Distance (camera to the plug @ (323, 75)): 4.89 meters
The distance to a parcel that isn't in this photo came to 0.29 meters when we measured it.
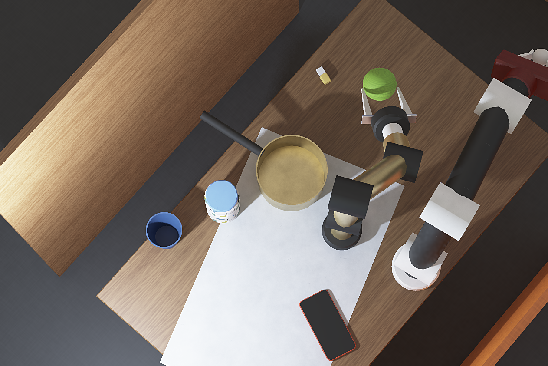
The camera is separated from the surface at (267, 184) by 4.84 meters.
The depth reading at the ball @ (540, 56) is 4.54 meters.
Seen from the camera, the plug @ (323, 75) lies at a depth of 4.89 meters.
